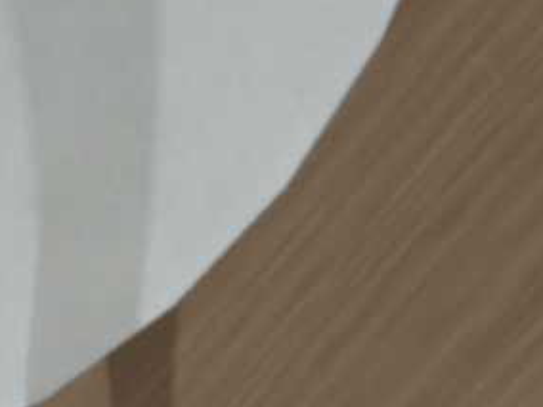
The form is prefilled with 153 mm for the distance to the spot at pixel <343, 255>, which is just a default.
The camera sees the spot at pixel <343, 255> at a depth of 116 mm.
